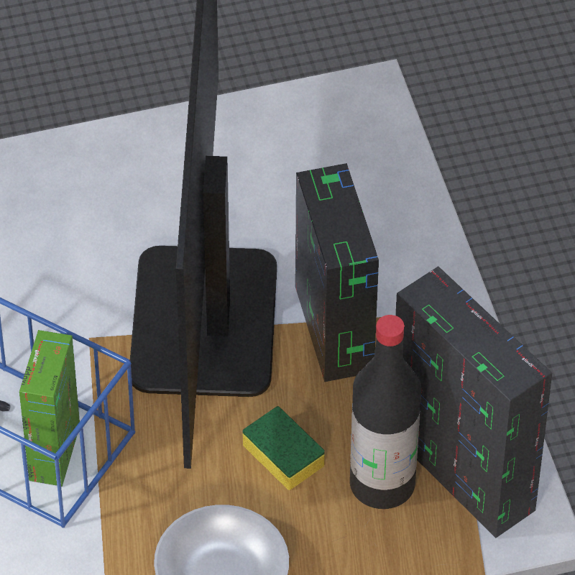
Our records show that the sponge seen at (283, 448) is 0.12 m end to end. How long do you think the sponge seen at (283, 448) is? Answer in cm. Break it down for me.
Actual size ≈ 12.0 cm (your figure)
Answer: 12.0 cm
